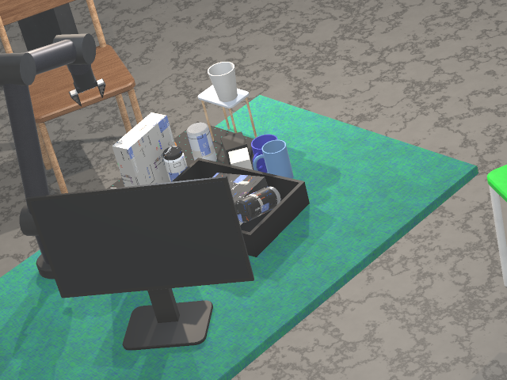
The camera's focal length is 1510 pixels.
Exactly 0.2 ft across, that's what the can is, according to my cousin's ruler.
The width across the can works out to 0.2 ft.
